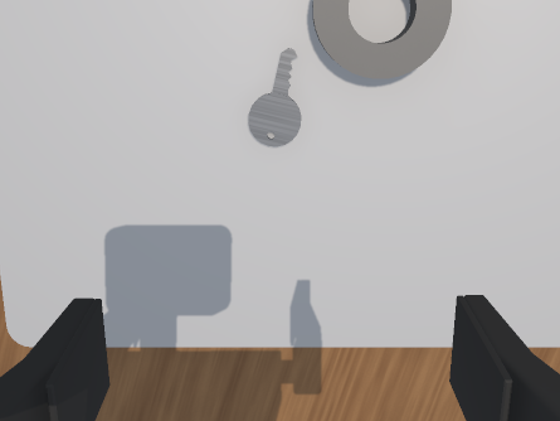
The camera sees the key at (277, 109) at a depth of 35.6cm.
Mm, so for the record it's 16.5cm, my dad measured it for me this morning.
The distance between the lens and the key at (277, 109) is 16.5cm.
